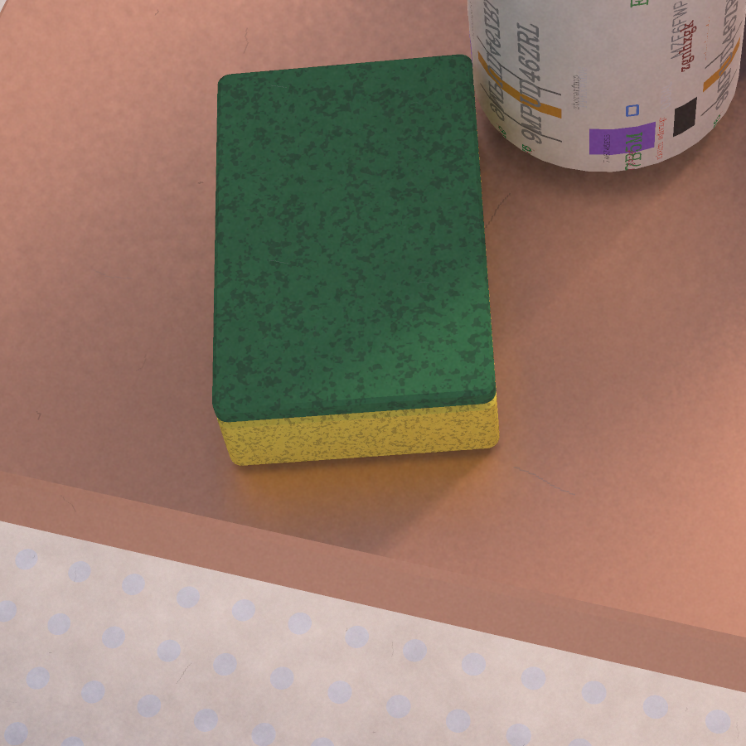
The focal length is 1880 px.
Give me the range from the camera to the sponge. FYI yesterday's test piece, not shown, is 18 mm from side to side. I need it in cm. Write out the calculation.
True span ≈ 6.6 cm
Opposite edges: (215, 270), (485, 250)
Span in the image = √((485 − 215)² + (270 − 250)²) = 271 px
Depth = focal length × true span / span in the image = 1880 × 6.6 / 271 = 45.8 cm
